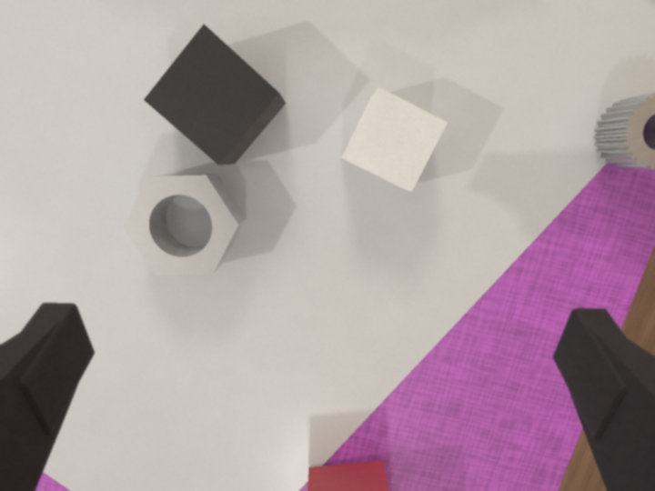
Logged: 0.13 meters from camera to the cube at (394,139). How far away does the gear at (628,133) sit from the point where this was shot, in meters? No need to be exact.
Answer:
about 0.14 meters
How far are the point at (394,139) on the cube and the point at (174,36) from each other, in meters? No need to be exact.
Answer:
about 0.08 meters
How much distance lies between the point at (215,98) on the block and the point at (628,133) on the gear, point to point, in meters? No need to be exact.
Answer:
about 0.12 meters
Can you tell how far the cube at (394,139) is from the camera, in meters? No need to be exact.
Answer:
0.13 meters
